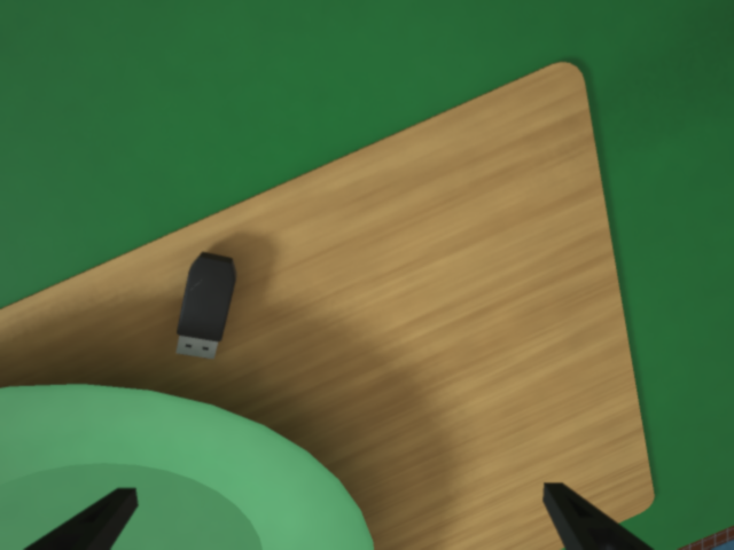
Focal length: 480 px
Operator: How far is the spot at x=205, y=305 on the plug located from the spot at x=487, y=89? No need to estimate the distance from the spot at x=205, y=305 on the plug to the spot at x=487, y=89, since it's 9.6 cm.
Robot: 9.6 cm
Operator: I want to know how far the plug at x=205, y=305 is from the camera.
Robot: 13.1 cm
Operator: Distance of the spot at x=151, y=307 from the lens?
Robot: 13.6 cm
